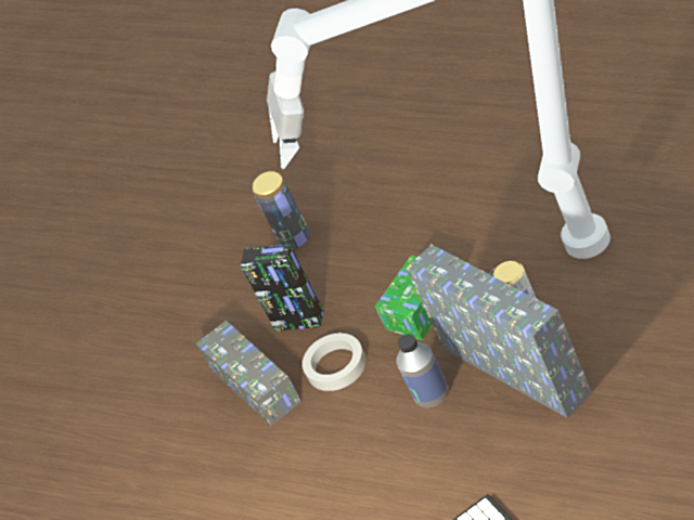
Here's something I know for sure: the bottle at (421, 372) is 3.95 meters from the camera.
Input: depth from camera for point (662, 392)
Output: Roughly 3.88 meters.
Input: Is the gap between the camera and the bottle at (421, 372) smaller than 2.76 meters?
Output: No.
